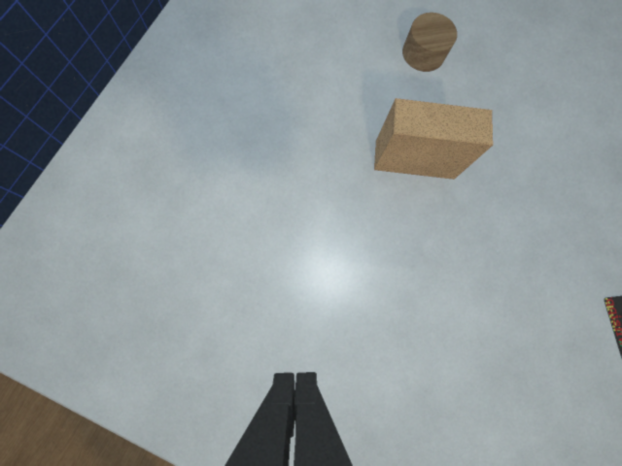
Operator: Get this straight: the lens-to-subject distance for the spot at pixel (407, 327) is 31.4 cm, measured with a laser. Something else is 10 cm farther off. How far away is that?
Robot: 41.4 cm
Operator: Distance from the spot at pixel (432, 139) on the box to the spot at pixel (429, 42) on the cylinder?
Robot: ~13.8 cm
